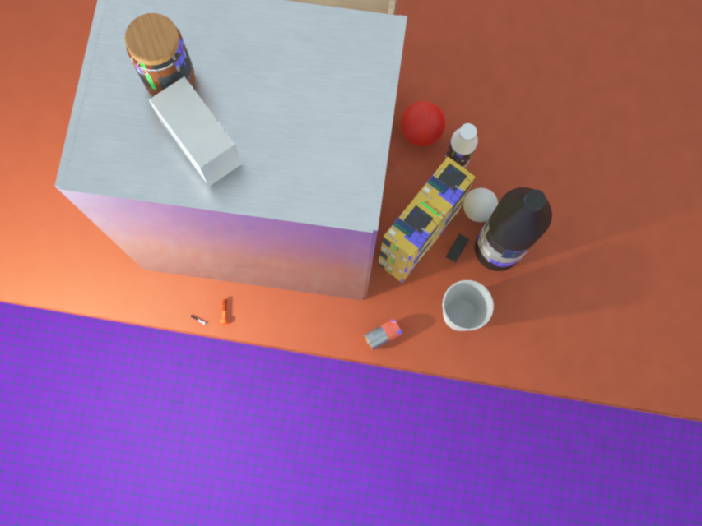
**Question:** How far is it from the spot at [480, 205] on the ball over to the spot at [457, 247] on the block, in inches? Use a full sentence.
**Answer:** Measured in 3D, the distance from the spot at [480, 205] on the ball to the spot at [457, 247] on the block is 3.6 inches.

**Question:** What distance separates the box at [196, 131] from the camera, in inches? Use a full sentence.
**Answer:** The z-distance from the camera to the box at [196, 131] is 40.2 inches.

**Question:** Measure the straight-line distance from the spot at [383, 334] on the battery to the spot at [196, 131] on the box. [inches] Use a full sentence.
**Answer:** As the crow flies, the spot at [383, 334] on the battery to the spot at [196, 131] on the box is 23.8 inches.

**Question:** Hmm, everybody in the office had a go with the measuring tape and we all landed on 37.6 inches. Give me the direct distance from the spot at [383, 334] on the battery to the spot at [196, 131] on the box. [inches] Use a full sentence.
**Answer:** The direct distance between the spot at [383, 334] on the battery and the spot at [196, 131] on the box works out to 37.6 inches.

